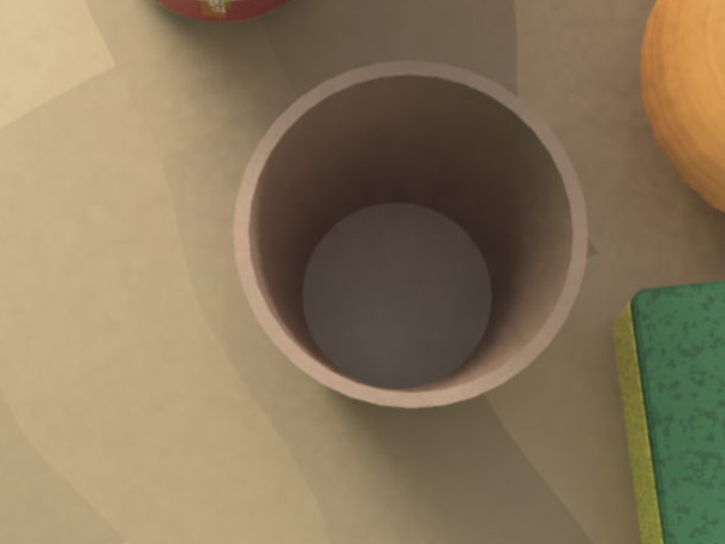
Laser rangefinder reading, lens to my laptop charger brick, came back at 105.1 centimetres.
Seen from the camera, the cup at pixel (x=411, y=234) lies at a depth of 52.9 centimetres.
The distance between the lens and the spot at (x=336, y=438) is 52.4 centimetres.
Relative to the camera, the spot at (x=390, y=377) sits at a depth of 52.3 centimetres.
